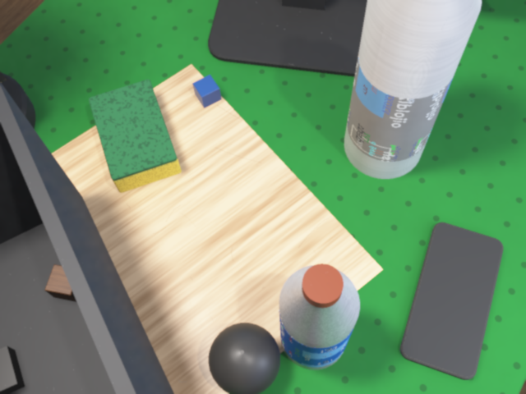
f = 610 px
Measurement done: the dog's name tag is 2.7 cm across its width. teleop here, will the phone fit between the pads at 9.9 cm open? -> Yes
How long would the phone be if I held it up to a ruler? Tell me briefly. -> Somewhere around 15 cm.
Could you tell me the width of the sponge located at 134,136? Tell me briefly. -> Around 7.2 cm across.
